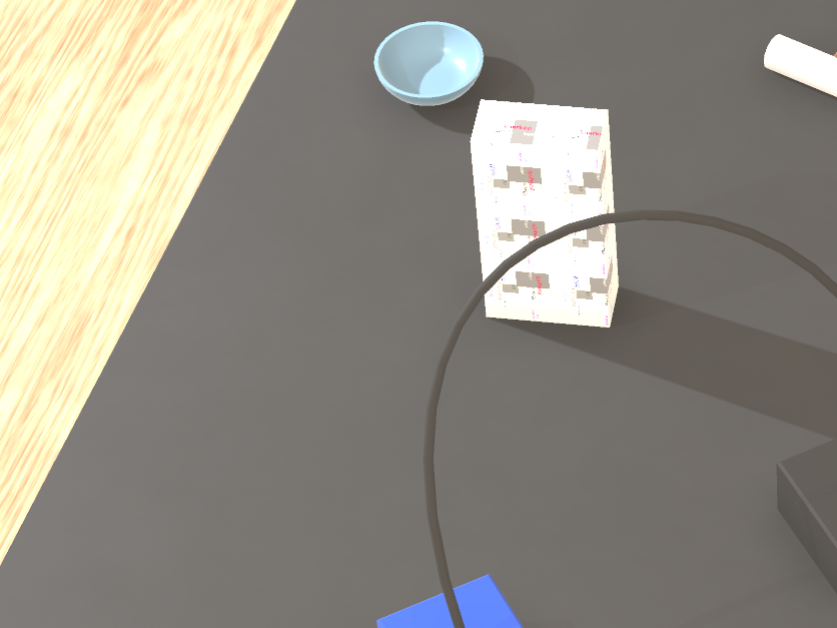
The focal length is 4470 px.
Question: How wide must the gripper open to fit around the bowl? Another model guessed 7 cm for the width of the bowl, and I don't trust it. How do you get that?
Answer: Depth: about 329.0 cm
Opposite edges: (374, 64), (482, 64)
Size in pixels = 482 - 374 = 108 px
Actual size = depth * size in pixels / focal length = 329.0 * 108 / 4470 = 7.9 cm
